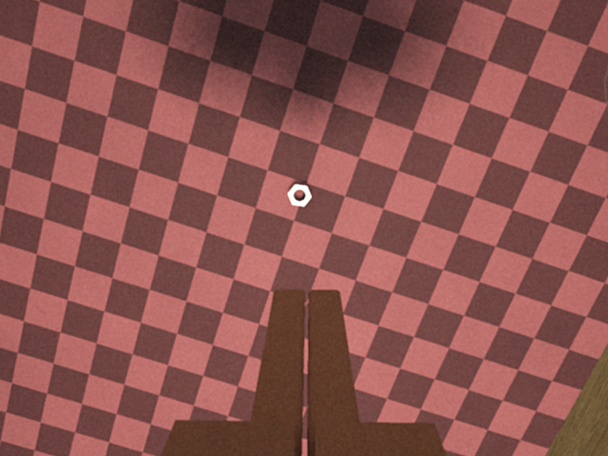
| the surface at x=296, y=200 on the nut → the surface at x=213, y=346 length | 0.123 m. |
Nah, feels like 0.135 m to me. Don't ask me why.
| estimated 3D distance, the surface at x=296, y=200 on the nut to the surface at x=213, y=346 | 0.123 m. |
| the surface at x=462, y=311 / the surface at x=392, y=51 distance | 0.176 m. |
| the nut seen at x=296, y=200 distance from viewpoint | 0.299 m. |
